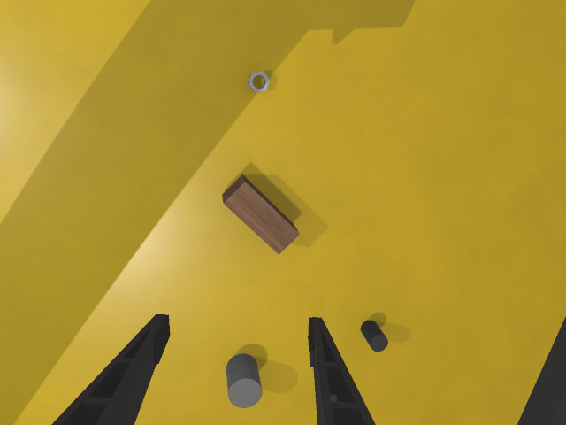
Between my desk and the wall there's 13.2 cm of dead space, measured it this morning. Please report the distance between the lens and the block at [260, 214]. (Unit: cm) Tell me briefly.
Roughly 40 centimeters from the viewpoint.
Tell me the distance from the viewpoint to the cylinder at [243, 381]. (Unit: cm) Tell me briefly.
42.8 centimeters.
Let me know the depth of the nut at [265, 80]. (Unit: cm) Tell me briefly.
Roughly 39.6 centimeters.
